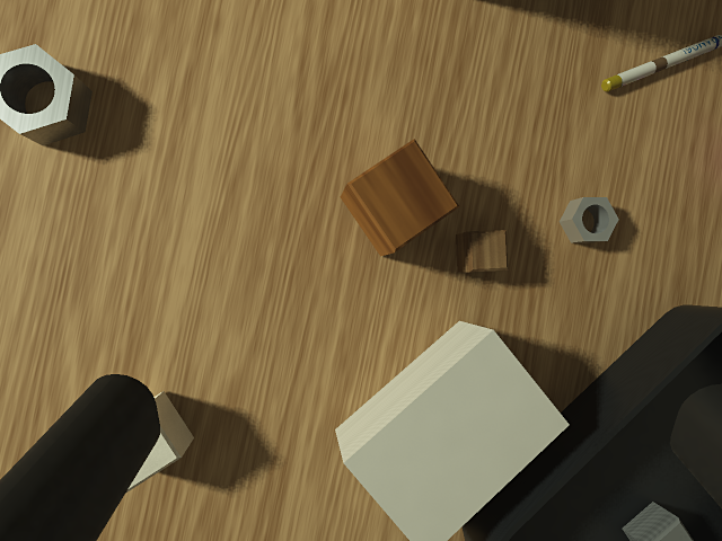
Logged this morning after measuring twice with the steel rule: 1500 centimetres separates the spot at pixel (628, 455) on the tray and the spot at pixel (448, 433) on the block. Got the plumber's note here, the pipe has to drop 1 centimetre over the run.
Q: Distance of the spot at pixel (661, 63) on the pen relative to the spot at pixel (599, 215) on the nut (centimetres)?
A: 10 centimetres
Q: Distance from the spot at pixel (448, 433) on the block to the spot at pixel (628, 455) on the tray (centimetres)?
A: 1500 centimetres can't be right. It looks like about 14 centimetres.
